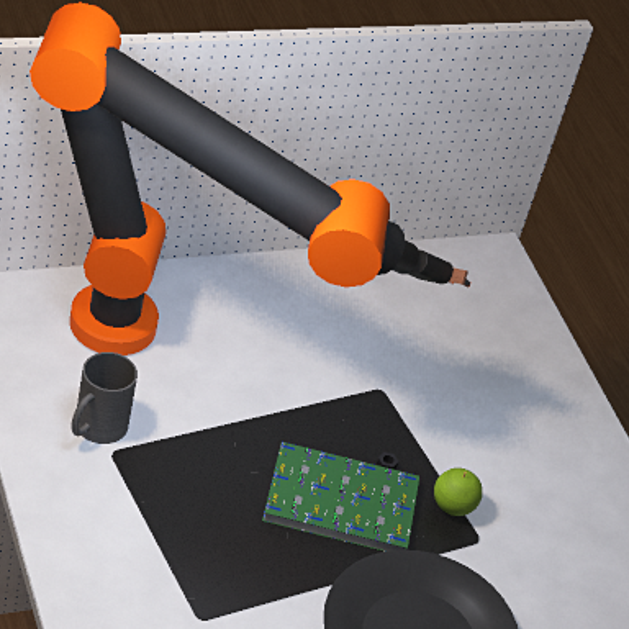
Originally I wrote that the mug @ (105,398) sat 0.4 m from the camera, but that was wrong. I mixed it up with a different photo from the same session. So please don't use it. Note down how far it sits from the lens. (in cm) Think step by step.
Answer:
Real size ≈ 7.3 cm
Edges: (79, 392), (132, 403)
Apparent size = √((132 − 79)² + (403 − 392)²) = 54 px
Focal length ≈ 1930 px
Depth = focal length × real size / apparent size = 1930 × 7.3 / 54 = 260.9 cm
